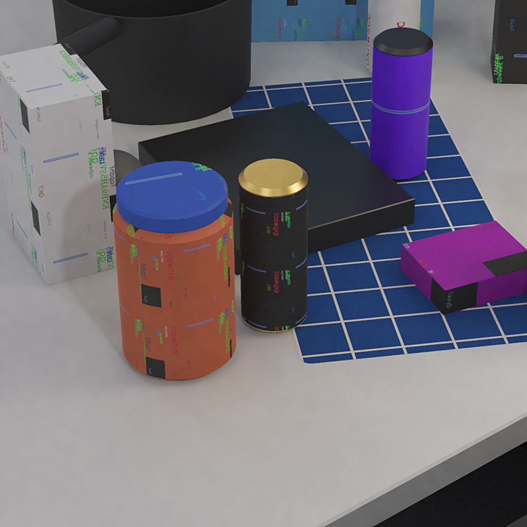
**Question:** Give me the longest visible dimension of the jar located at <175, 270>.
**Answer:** roughly 166 millimeters

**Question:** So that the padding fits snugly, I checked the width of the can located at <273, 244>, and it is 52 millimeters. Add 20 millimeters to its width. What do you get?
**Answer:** 72 millimeters

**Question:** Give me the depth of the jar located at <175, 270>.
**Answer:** roughly 1112 millimeters

